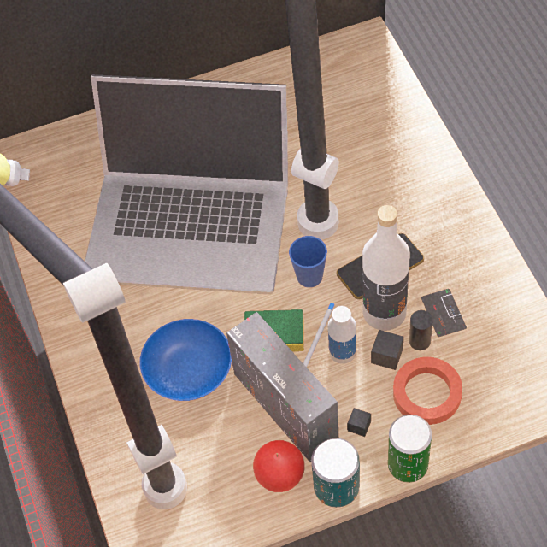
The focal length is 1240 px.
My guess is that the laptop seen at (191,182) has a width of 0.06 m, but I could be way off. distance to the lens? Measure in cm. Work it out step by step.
Physical size ≈ 34.6 cm
Edge pixels: (103, 180), (287, 189)
Size in pixels = sqrt((287 - 103)^2 + (189 - 180)^2) = 184 px
Depth = focal length * physical size / size in pixels = 1240 * 34.6 / 184 = 233.2 cm
